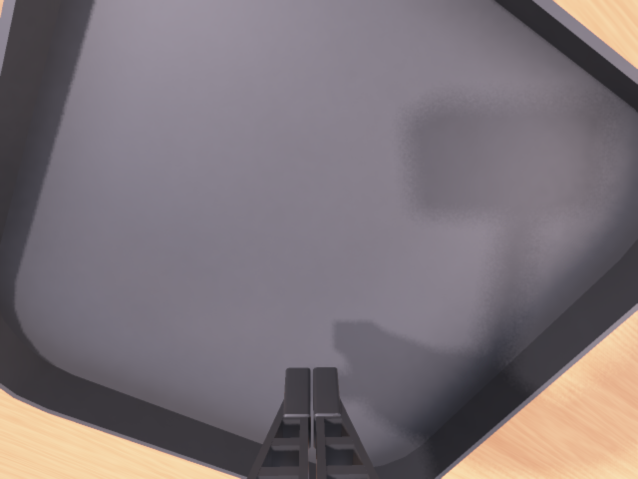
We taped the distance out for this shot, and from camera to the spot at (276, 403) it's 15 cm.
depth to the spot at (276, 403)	15 cm.
